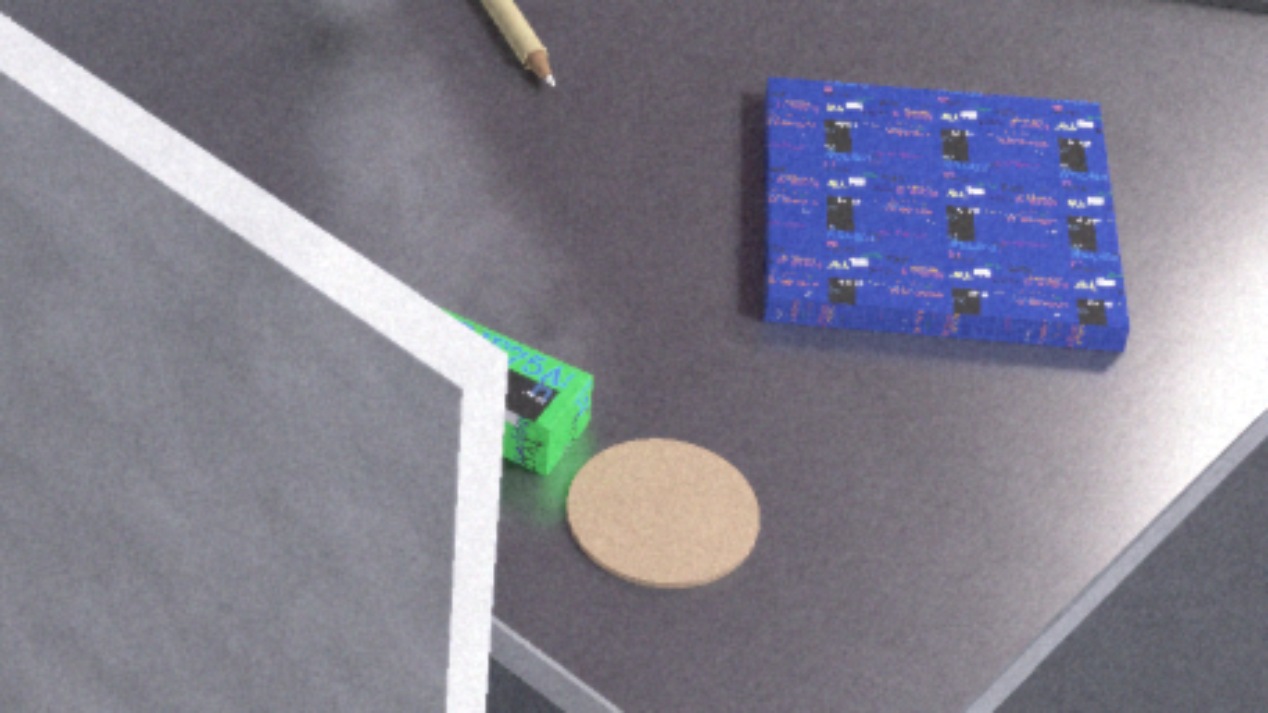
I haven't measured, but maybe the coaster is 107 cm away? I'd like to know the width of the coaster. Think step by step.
Depth ~ 152.6 cm
Edges: (567, 513), (758, 513)
Size in the image = 758 - 567 = 191 px
Focal length ~ 2930 px
Real size = depth * size in the image / focal length = 152.6 * 191 / 2930 = 9.9 cm
